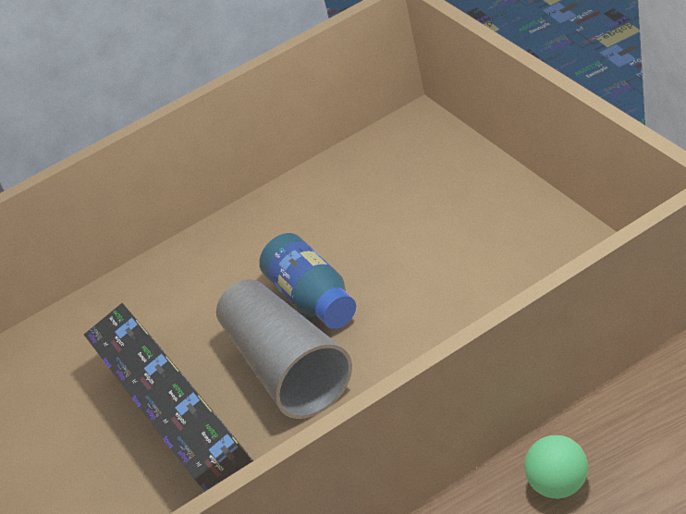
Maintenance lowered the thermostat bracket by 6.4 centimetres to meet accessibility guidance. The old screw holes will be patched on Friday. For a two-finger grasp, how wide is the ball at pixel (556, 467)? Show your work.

Distance from the camera ≈ 90.6 cm
Edge pixels: (524, 466), (587, 466)
Size in the image = 587 − 524 = 63 px
Focal length ≈ 1350 px
Real size = distance from the camera × size in the image / focal length = 90.6 × 63 / 1350 = 4.2 cm
